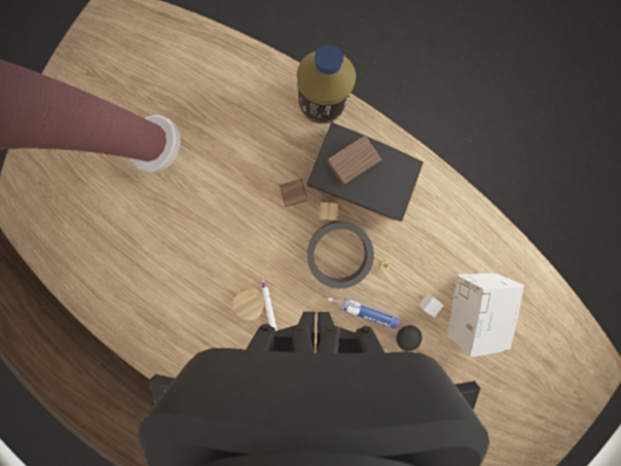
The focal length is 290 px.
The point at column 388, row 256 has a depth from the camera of 427 millimeters.
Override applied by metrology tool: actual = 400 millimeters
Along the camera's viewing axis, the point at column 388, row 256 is 400 millimeters out.
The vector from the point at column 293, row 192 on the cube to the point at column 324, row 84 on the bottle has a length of 140 millimeters.
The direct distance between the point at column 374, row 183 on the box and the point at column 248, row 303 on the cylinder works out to 231 millimeters.
